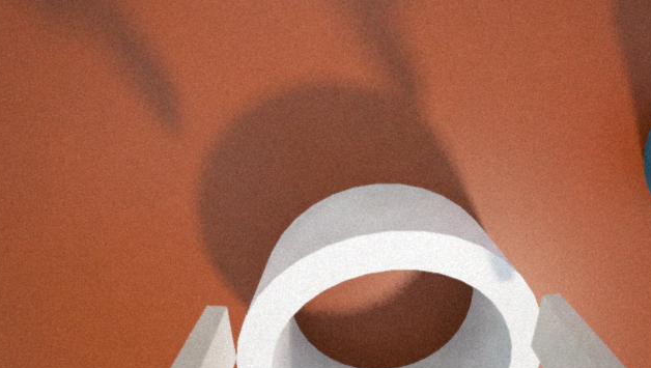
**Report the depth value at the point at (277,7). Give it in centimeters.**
13.8 cm, roughly.

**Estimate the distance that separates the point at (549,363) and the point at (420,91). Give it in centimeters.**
I get 9.8 cm.

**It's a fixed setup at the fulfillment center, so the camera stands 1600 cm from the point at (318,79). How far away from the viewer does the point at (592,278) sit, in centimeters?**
It's roughly 15.8 cm from the lens.

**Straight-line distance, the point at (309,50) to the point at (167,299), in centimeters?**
12 cm

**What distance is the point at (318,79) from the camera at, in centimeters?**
About 14.4 cm, going by the photo. Is 1600 cm a typo?

